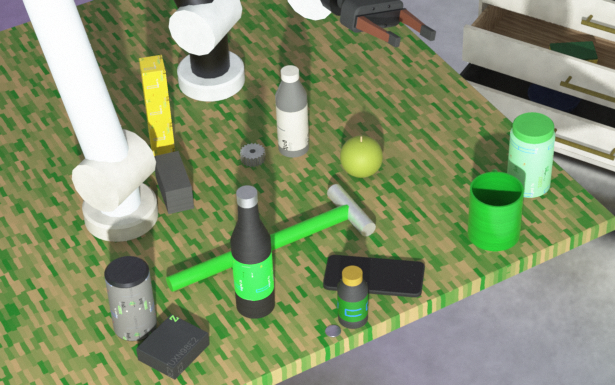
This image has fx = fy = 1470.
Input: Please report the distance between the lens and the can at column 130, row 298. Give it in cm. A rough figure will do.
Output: About 215 cm
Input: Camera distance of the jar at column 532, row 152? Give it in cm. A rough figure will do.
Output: About 236 cm
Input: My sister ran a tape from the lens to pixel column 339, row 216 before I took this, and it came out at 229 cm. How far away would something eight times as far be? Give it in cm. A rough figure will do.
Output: 1832 cm
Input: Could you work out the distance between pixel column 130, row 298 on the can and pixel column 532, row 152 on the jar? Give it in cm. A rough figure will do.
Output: About 66 cm
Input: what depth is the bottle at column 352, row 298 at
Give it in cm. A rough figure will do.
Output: About 210 cm
